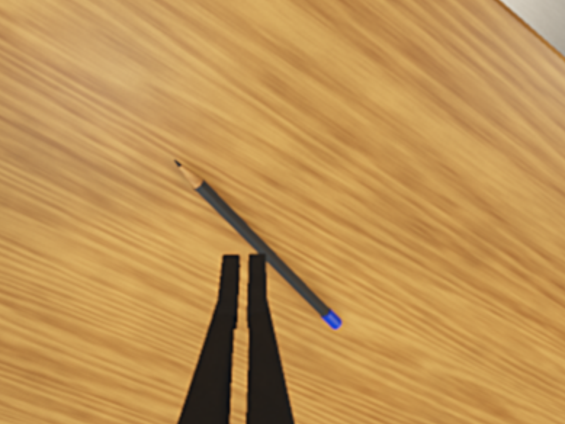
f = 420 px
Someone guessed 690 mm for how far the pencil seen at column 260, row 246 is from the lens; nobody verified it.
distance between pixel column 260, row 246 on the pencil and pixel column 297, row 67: 93 mm
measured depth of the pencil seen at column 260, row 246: 222 mm
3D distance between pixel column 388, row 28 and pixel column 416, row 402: 259 mm
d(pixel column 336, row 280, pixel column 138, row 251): 110 mm
